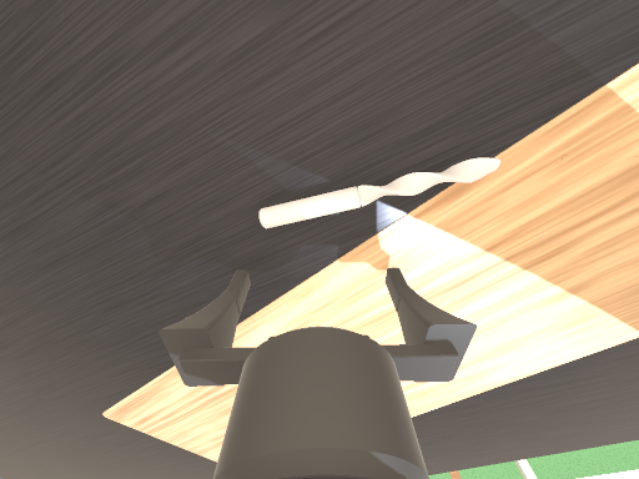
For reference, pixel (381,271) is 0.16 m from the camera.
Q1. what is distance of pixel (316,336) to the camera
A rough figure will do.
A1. 0.08 m

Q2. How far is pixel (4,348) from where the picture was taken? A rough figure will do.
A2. 0.2 m

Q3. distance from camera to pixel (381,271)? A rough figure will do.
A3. 0.16 m

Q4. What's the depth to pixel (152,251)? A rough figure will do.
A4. 0.15 m

